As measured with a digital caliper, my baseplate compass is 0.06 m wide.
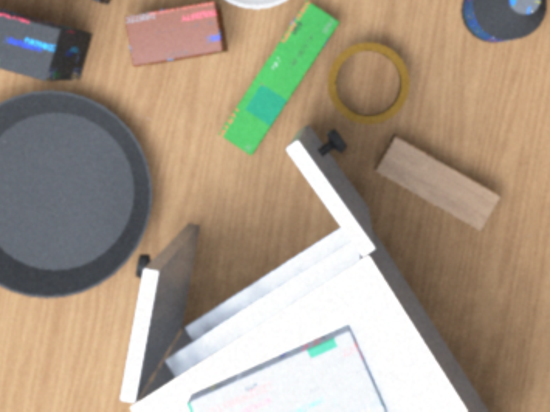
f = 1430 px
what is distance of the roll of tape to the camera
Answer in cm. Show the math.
Physical size: about 9.8 cm
Opposite edges: (327, 82), (408, 82)
Size in the image = 408 - 327 = 81 px
Depth = focal length * physical size / size in the image = 1430 * 9.8 / 81 = 173.0 cm
